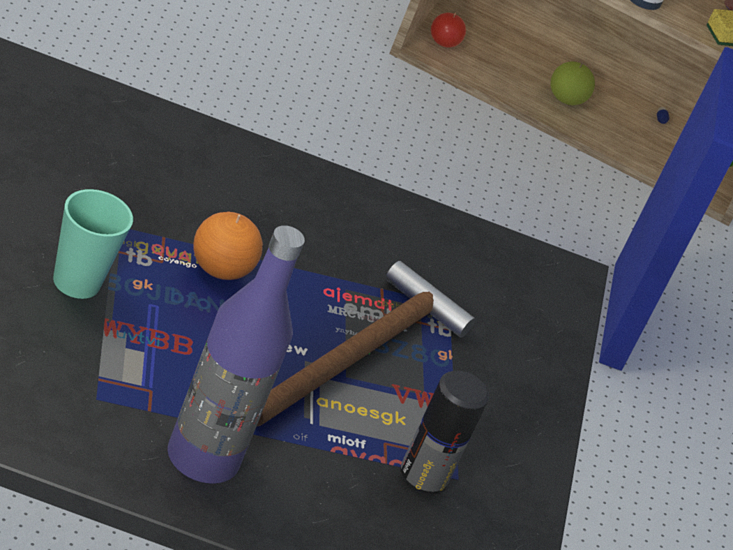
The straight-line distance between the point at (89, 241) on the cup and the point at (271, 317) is 0.3 meters.
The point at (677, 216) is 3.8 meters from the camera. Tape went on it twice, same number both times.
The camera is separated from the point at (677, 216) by 3.8 meters.
